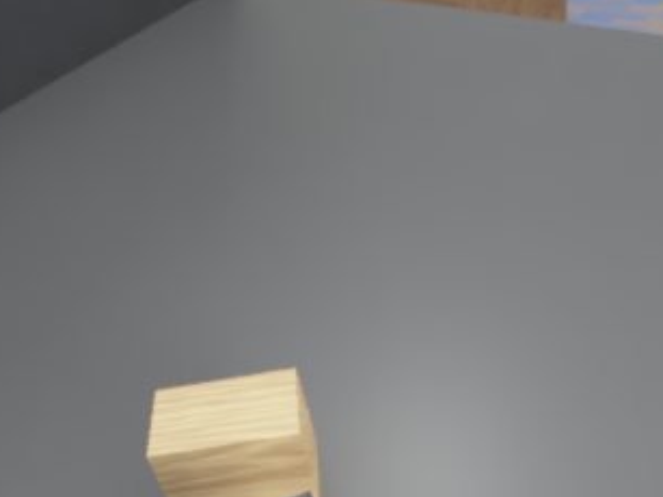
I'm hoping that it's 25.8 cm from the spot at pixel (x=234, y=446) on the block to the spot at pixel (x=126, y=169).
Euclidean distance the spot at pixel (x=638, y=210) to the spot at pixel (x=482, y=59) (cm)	23.8
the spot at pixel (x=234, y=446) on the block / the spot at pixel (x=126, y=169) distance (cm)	36.5
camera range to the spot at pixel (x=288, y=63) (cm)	76.9
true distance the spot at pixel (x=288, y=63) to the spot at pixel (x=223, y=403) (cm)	45.8
